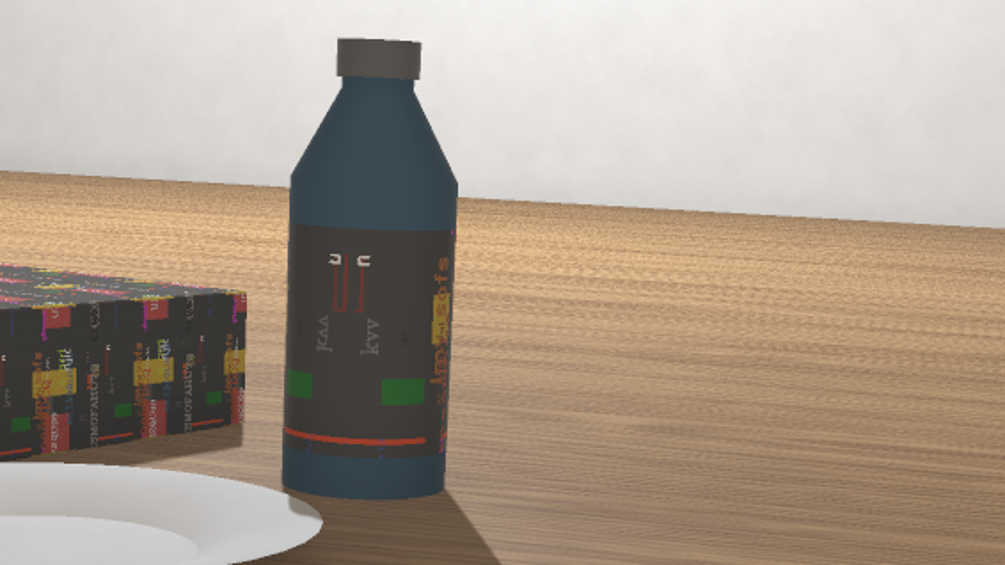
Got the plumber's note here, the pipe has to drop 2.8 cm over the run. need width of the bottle roughly 5.9 cm
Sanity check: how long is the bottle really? roughly 16.1 cm
